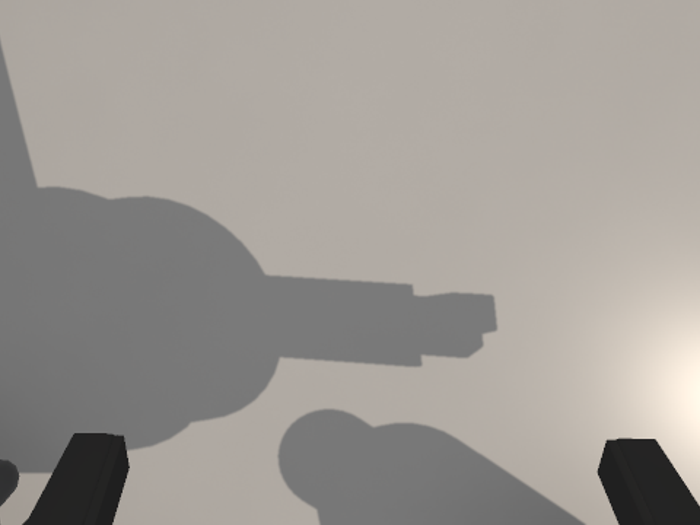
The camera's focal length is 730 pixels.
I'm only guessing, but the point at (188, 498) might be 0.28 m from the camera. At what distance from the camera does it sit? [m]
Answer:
0.224 m
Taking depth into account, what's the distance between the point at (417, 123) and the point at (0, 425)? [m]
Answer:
0.158 m
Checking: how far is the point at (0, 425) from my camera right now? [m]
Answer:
0.225 m
